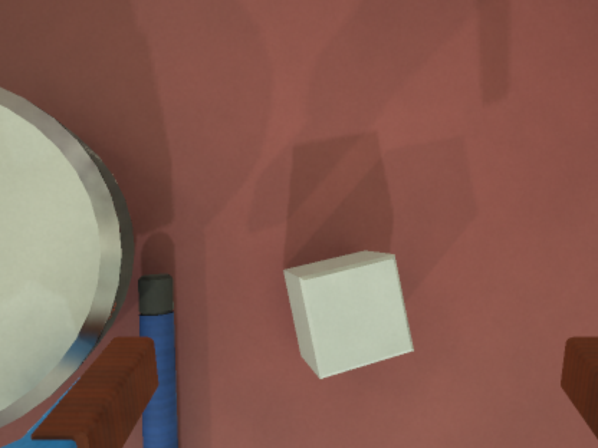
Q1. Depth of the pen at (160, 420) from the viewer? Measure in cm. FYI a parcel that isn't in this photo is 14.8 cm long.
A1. Approx. 15 cm.

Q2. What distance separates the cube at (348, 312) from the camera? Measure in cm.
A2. Approx. 14.1 cm.

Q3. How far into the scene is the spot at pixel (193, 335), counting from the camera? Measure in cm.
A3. Approx. 16.1 cm.

